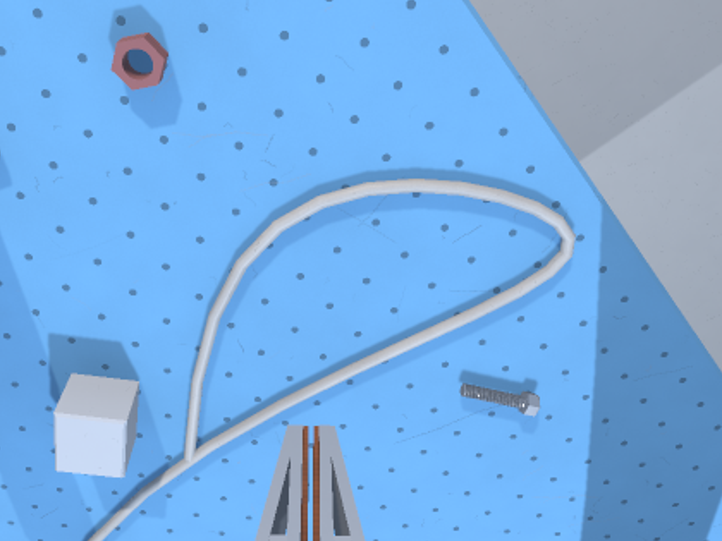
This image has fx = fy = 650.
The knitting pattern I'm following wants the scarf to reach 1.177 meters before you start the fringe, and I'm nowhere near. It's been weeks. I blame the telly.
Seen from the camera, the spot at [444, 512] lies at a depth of 0.349 meters.
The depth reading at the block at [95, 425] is 0.264 meters.
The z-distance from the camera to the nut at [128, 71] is 0.209 meters.
